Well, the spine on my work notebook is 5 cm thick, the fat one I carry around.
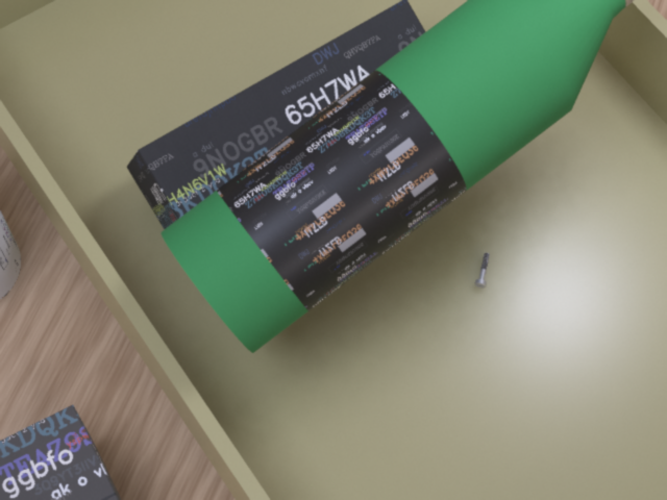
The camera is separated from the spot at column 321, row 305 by 81.7 cm.
